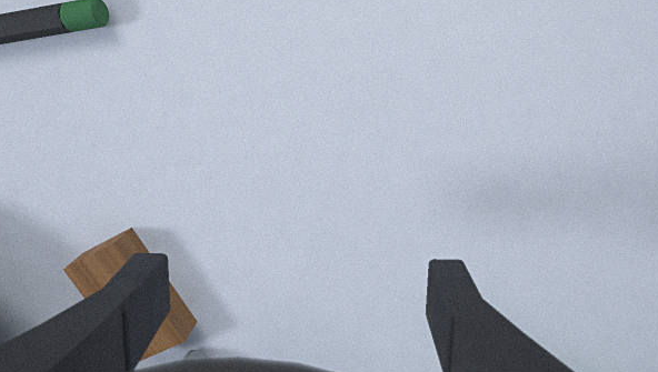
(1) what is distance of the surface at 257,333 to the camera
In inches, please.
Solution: 9.7 inches.
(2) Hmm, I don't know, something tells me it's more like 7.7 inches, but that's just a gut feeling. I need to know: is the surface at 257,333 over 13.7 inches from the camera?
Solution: Nope.
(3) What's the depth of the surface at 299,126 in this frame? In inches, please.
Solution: 8.3 inches.
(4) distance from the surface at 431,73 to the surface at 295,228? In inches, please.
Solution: 3 inches.
